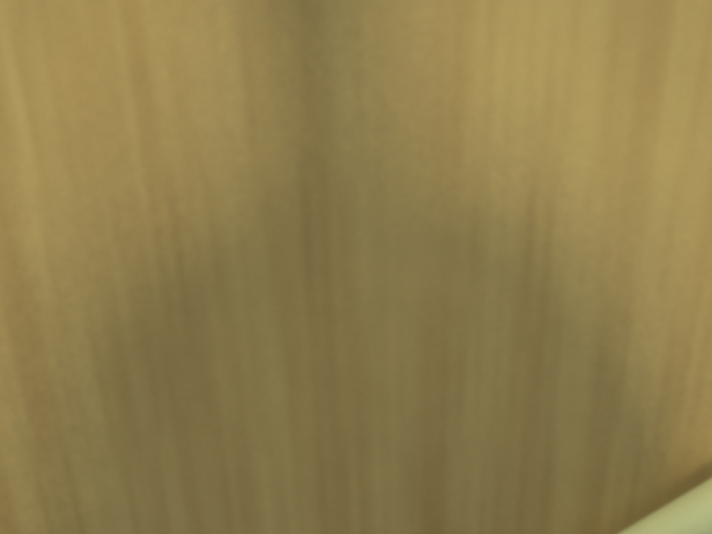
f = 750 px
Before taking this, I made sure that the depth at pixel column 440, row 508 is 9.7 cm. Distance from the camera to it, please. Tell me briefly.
That's 9.7 cm.
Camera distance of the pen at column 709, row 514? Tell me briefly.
That's 8.9 cm.
